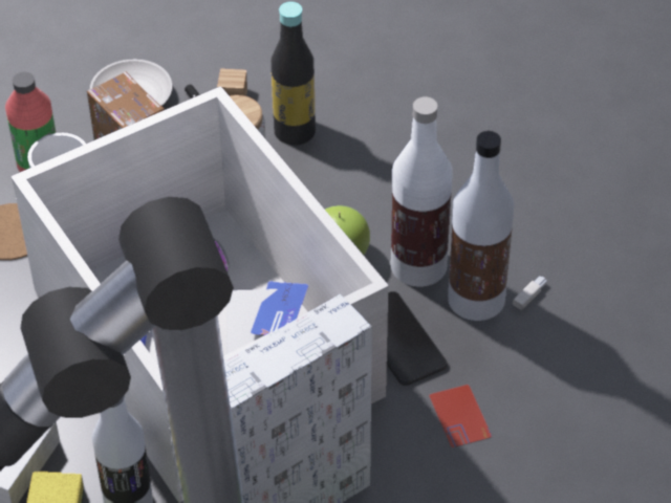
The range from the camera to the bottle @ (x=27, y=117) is 2.54 metres.
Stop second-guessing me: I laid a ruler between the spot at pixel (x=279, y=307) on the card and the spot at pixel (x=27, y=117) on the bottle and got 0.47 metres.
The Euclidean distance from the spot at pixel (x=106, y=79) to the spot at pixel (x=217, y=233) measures 0.34 metres.
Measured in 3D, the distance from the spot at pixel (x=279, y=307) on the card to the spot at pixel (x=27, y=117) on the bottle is 0.47 metres.
